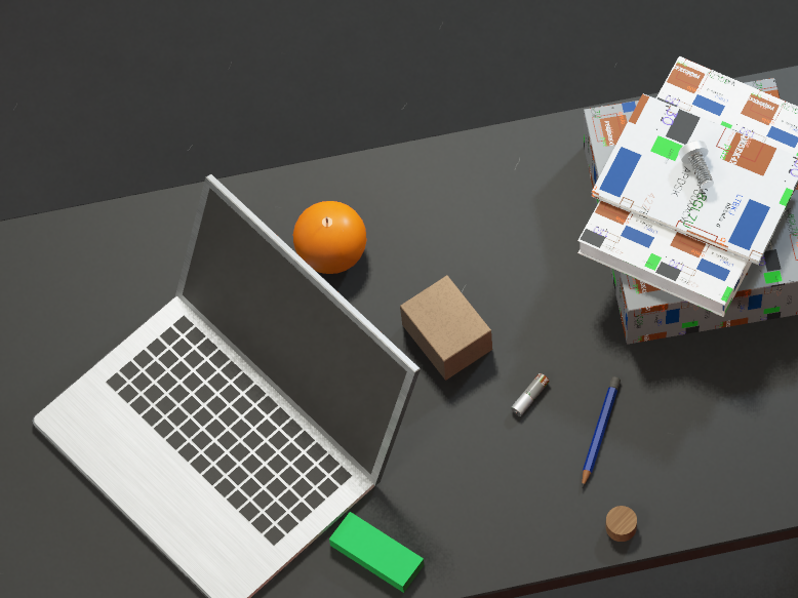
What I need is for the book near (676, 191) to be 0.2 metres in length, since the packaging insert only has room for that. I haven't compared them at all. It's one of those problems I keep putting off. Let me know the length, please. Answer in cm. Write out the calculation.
Depth ≈ 324.7 cm
Endpoints: (617, 144), (783, 212)
Apparent size = sqrt((783 - 617)^2 + (212 - 144)^2) = 179 px
Focal length ≈ 3070 px
Actual size = depth * apparent size / focal length = 324.7 * 179 / 3070 = 18.9 cm
